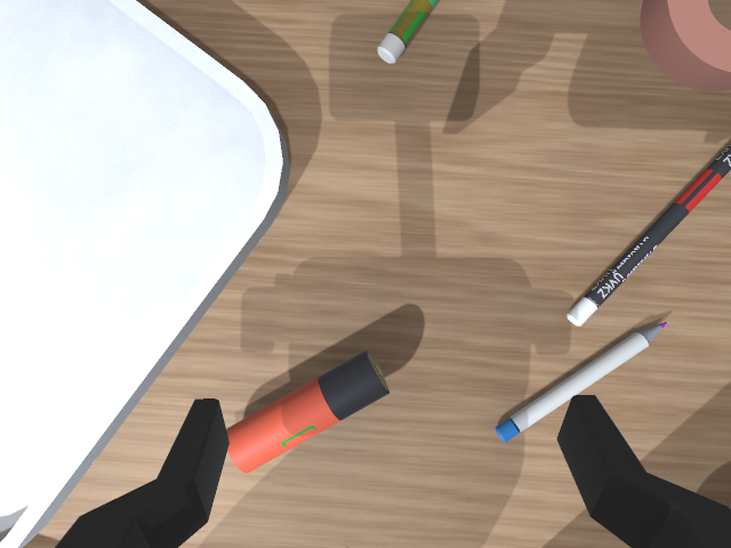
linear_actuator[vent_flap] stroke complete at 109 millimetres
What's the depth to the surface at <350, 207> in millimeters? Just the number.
209
